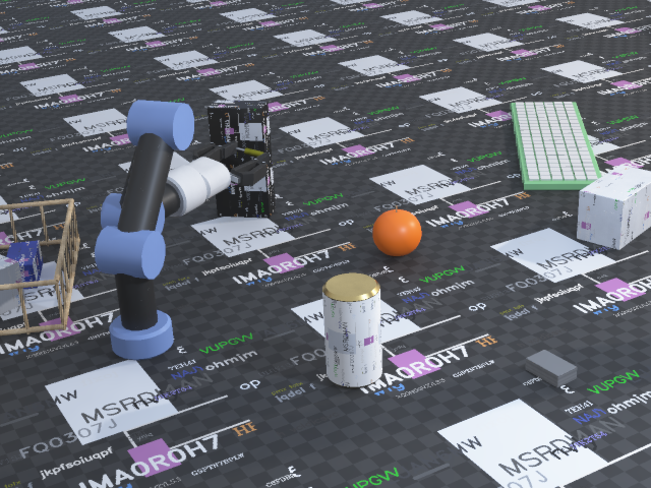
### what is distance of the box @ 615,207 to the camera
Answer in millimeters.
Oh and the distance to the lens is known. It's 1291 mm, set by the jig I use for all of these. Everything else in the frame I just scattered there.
1291 mm.

